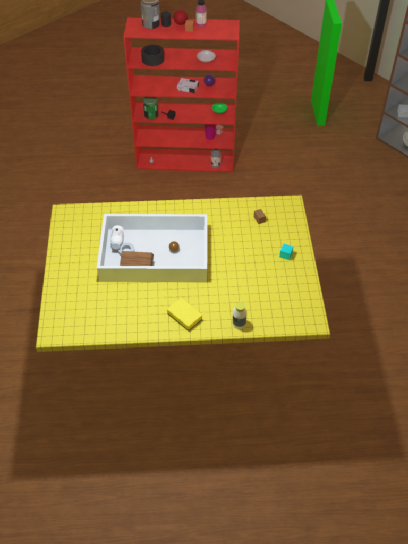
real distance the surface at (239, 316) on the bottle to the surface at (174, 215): 0.5 meters
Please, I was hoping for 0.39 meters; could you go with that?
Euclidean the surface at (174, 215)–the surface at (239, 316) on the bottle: 0.5 meters
